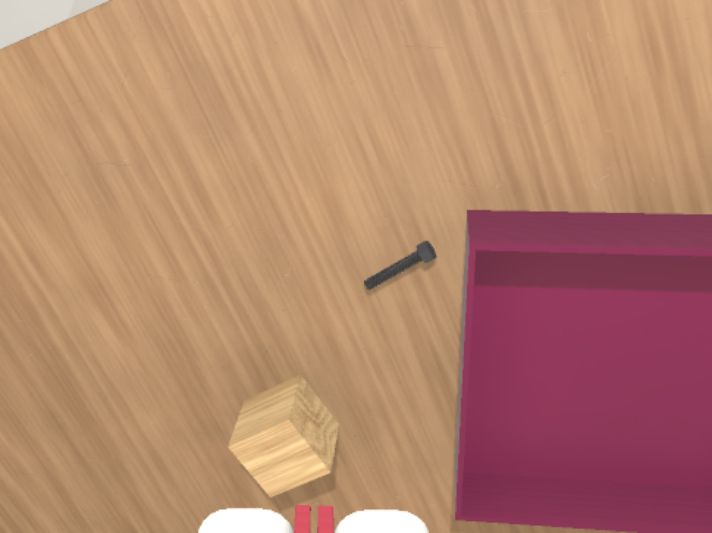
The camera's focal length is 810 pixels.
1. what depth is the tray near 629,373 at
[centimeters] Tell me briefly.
The depth at the tray near 629,373 is 42.1 centimetres.
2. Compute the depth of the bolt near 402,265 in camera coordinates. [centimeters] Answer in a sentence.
The distance from the camera to the bolt near 402,265 is 40 centimetres.
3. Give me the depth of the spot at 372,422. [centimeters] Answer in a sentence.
The camera sees the spot at 372,422 at a depth of 45.6 centimetres.
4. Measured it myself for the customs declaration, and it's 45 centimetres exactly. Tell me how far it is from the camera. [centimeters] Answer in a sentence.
The camera sees the spot at 372,422 at a depth of 45 centimetres.
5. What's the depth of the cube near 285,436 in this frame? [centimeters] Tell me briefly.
The cube near 285,436 sits 41.1 centimetres from the camera.
